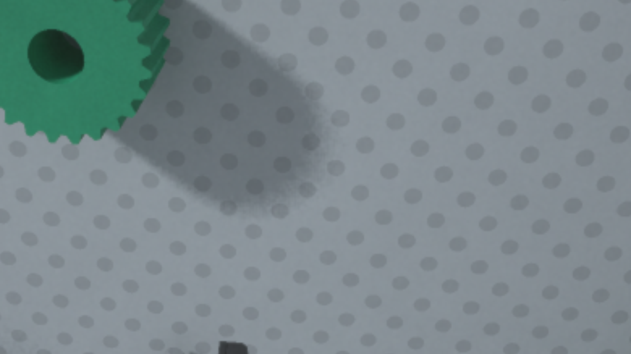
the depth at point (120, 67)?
15.8 cm

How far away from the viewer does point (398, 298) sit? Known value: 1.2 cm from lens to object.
1.2 cm can't be right. It looks like about 21.5 cm.

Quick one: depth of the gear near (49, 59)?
16.7 cm

